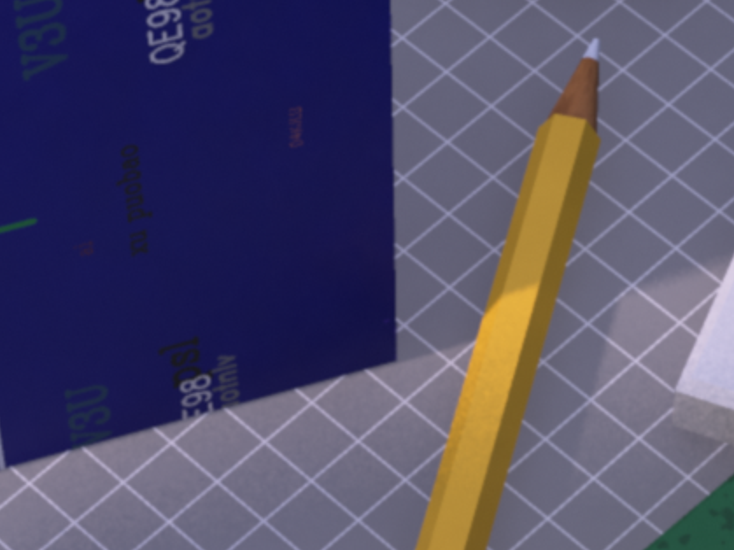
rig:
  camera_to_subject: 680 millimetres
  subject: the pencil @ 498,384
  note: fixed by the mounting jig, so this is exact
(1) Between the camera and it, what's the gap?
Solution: 680 millimetres
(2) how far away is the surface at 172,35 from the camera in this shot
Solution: 610 millimetres
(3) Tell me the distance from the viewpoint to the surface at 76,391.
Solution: 672 millimetres
